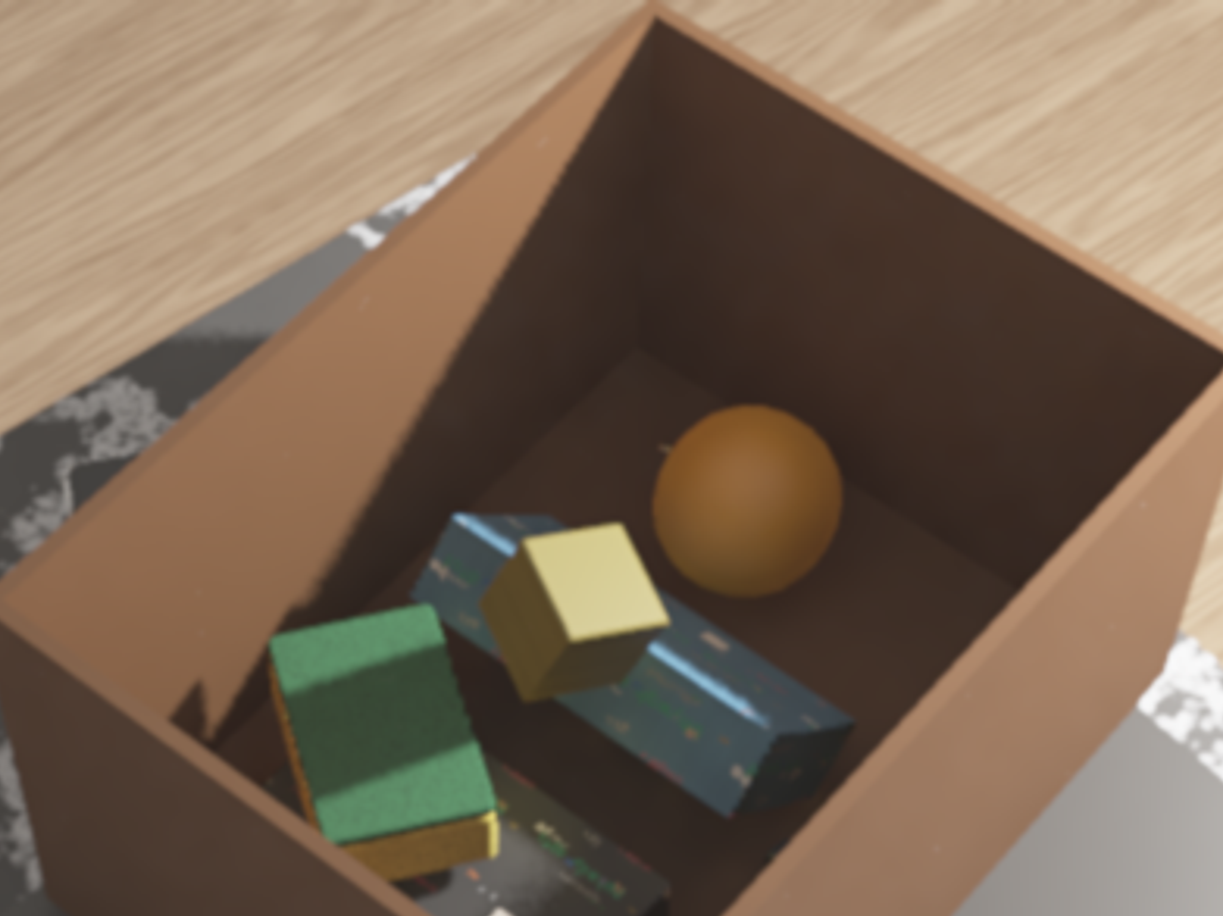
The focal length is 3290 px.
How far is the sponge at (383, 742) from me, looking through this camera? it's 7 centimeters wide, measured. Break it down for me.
Real size ~ 7.0 cm, as given
Edge pixels: (294, 771), (466, 724)
Size in the image = sqrt((466 - 294)**2 + (771 - 724)**2) = 178 px
Depth = focal length * real size / size in the image = 3290 * 7.0 / 178 = 129.4 cm
